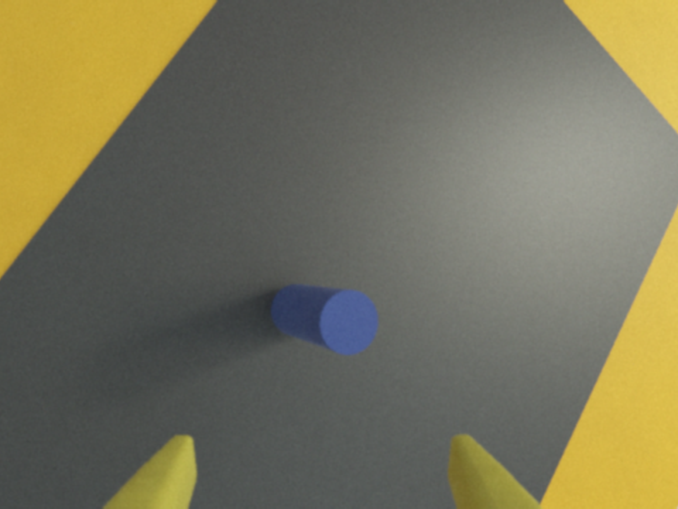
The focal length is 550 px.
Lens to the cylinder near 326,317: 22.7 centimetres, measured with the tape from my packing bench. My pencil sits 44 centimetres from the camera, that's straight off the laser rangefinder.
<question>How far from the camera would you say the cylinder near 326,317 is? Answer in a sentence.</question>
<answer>Measured from the camera, the cylinder near 326,317 is 22.7 centimetres away.</answer>
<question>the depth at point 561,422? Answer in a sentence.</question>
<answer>The depth of point 561,422 is 36.8 centimetres.</answer>
